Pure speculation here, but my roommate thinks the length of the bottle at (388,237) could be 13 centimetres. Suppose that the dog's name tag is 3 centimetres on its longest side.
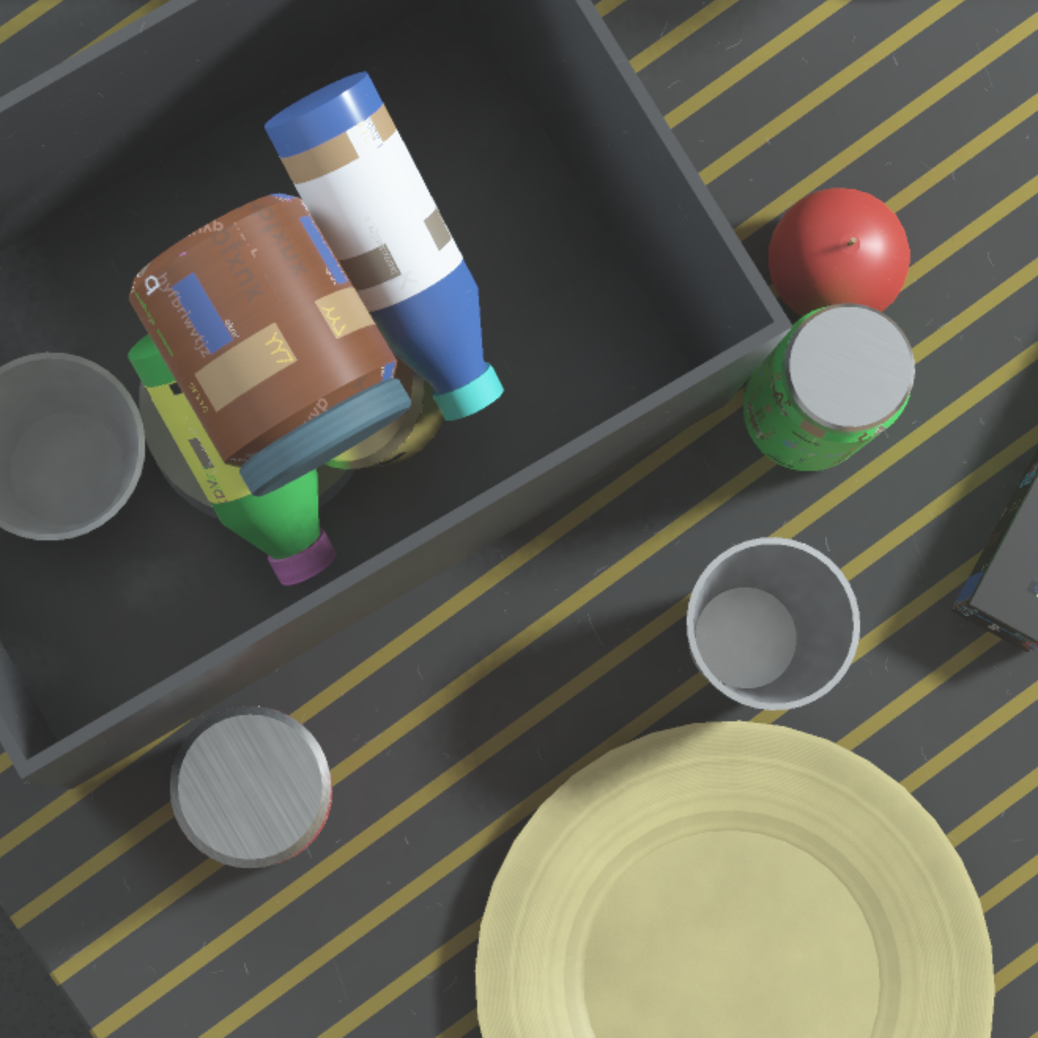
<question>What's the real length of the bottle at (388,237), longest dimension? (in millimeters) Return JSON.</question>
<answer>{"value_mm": 160}</answer>
